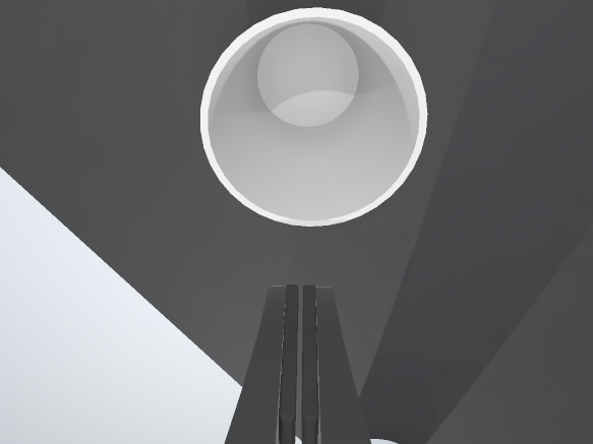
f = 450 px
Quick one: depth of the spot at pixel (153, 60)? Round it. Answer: 25 cm.
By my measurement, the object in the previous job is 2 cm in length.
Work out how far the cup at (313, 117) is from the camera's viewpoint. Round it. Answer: 26 cm.
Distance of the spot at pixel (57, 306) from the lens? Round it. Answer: 118 cm.
